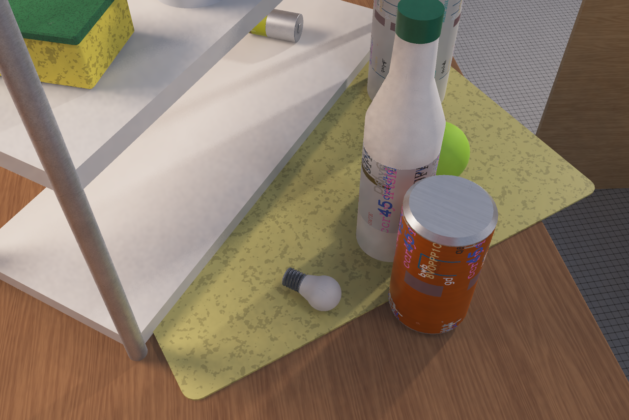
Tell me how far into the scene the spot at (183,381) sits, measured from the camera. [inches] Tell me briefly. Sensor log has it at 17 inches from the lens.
It's 17 inches away.

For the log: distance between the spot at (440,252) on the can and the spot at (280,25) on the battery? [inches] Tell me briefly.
It comes to 14.4 inches.

